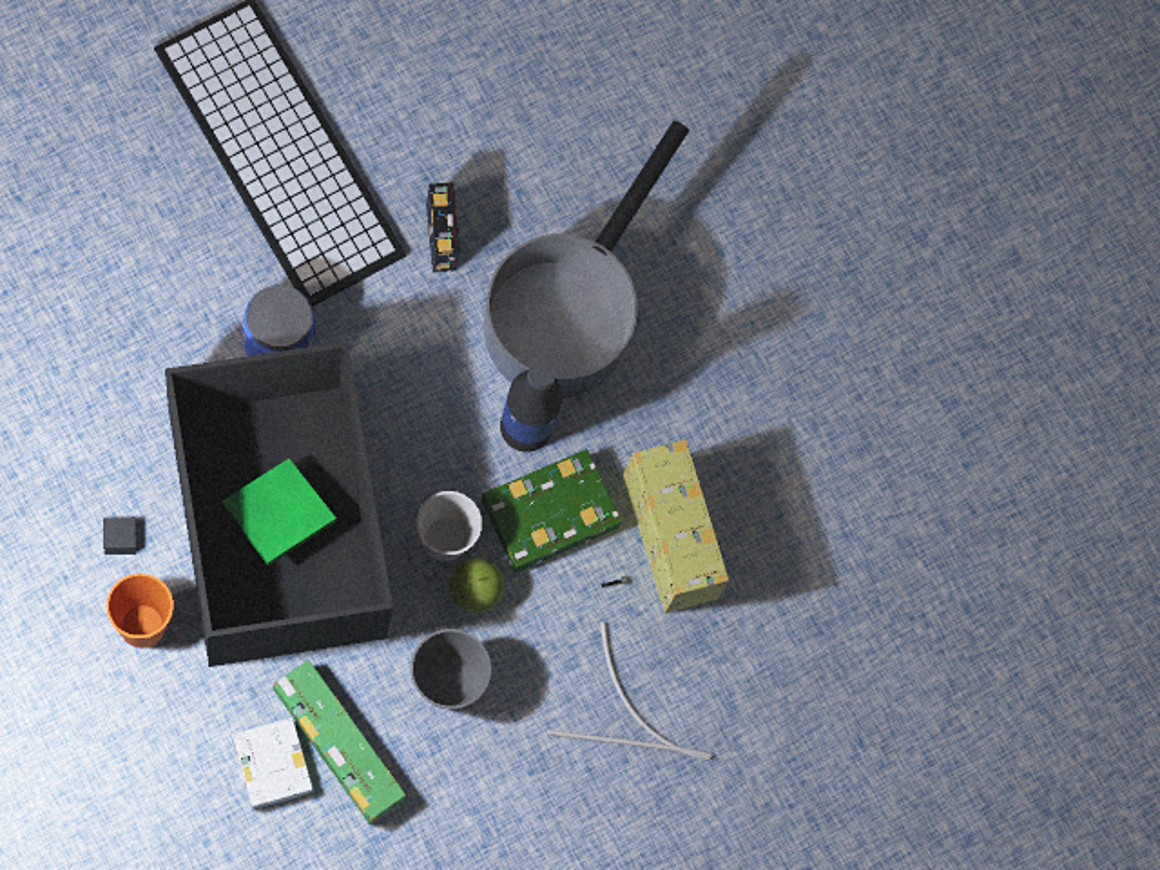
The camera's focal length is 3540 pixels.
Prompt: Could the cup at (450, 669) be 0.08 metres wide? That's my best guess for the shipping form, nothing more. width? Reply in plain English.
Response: The cup at (450, 669) measures 0.09 metres across.

